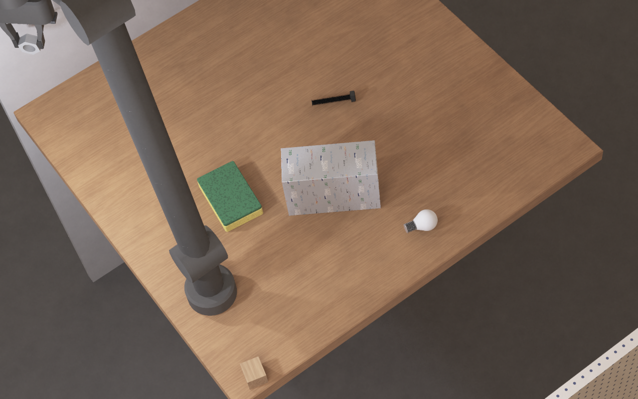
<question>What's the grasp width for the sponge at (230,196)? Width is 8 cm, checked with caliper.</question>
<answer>8 cm</answer>
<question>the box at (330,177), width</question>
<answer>about 17 cm</answer>
